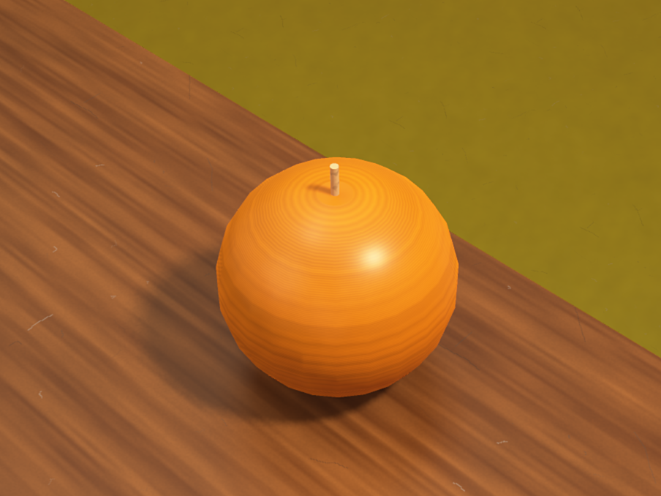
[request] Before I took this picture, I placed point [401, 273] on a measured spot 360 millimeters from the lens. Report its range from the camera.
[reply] 360 millimeters
